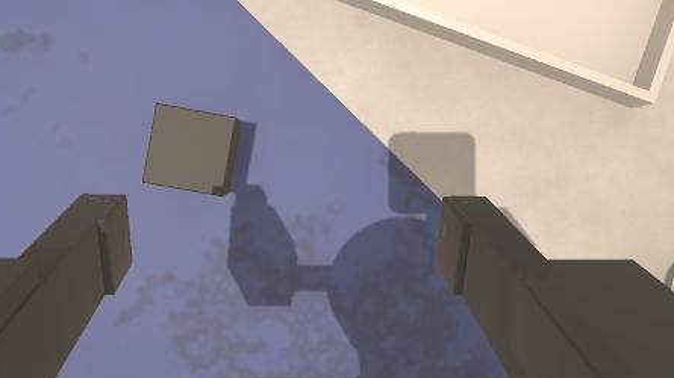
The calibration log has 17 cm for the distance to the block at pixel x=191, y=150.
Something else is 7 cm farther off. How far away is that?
24 cm
